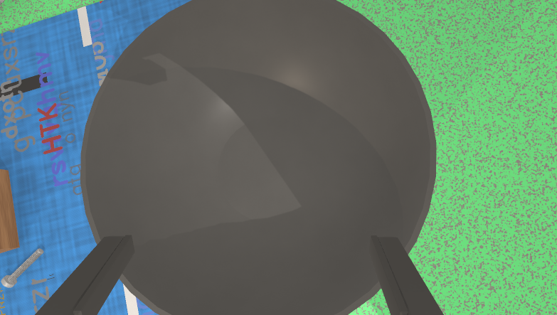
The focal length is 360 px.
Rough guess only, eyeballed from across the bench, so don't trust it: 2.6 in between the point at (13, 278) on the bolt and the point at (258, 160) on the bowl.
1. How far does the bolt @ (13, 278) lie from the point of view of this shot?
10.7 in
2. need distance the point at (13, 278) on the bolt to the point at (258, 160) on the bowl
8.1 in
